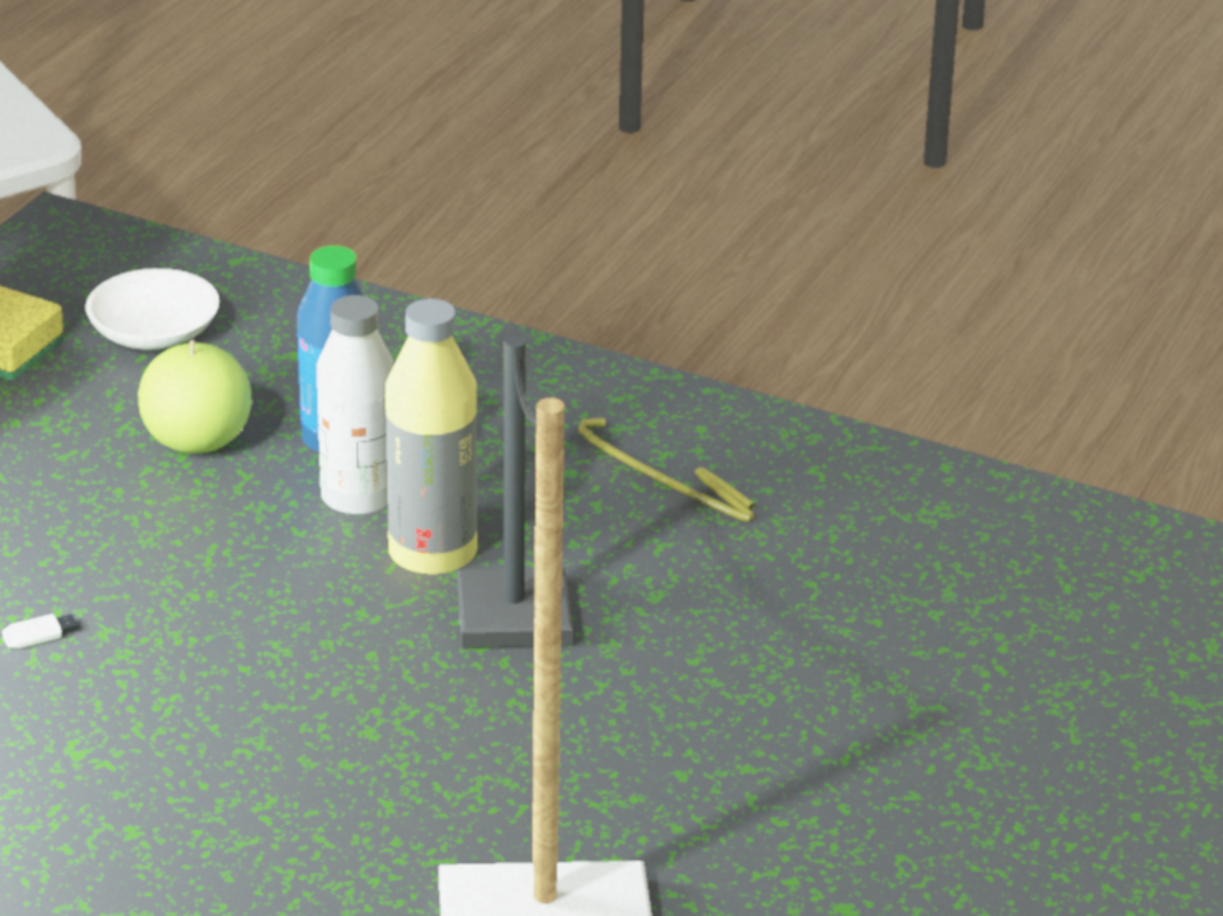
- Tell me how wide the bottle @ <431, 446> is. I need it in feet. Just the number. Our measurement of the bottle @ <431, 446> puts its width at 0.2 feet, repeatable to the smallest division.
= 0.2
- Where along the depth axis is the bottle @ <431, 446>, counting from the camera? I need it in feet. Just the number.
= 7.4
